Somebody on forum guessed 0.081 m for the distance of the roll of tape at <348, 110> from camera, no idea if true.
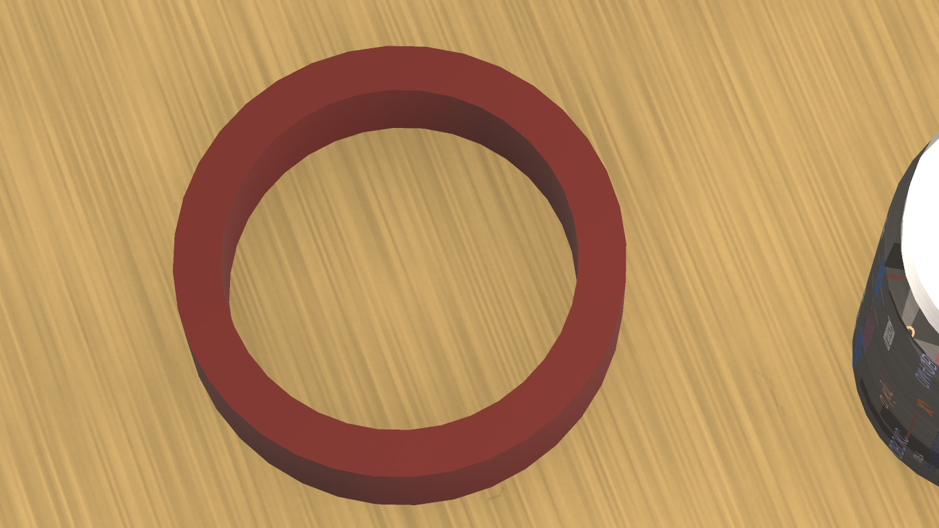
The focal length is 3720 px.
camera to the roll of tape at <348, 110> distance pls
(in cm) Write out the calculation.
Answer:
Physical size ≈ 9.6 cm
Edge pixels: (173, 269), (625, 281)
Apparent size = √((625 - 173)² + (281 - 269)²) = 452 px
Depth = focal length × physical size / apparent size = 3720 × 9.6 / 452 = 79.0 cm
